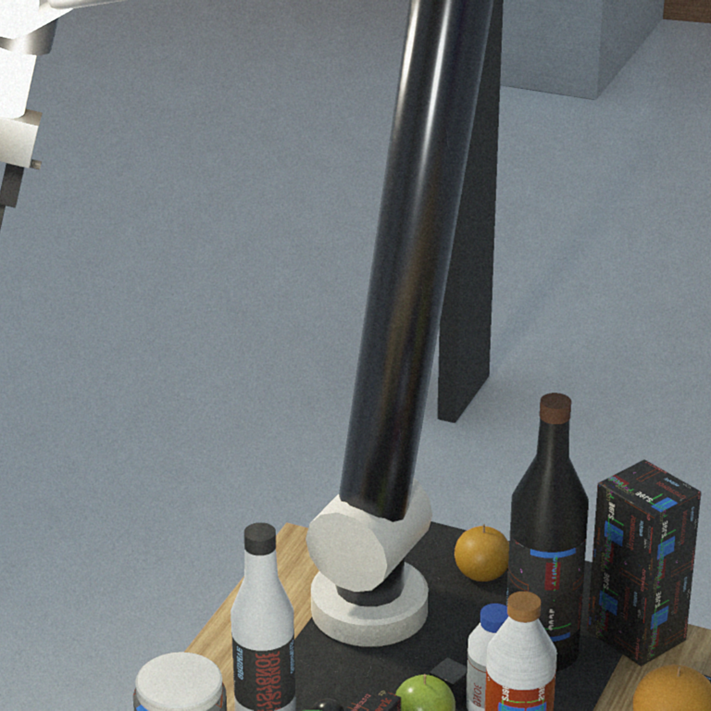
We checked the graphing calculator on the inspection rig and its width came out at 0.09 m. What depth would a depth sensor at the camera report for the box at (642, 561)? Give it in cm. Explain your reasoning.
Real size ≈ 10.0 cm
Edge pixels: (592, 557), (693, 567)
Apparent size = √((693 - 592)² + (567 - 557)²) = 101 px
Focal length ≈ 2030 px
Depth = focal length · real size / apparent size = 2030 · 10.0 / 101 = 201.0 cm
